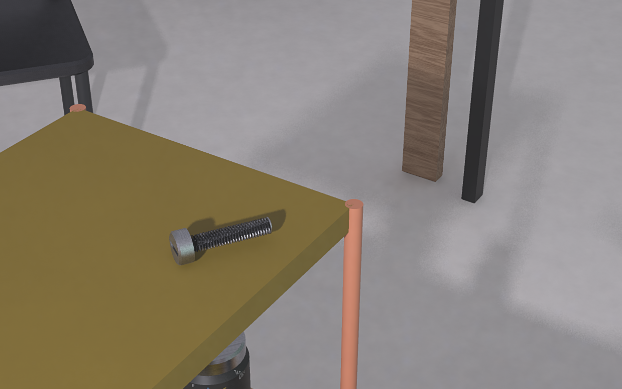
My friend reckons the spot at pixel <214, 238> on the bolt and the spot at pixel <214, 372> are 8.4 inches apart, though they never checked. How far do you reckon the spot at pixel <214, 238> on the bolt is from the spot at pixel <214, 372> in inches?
~10.4 inches.

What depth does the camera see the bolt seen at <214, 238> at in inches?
~22.4 inches.

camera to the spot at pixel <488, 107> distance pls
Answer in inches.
~93.3 inches.

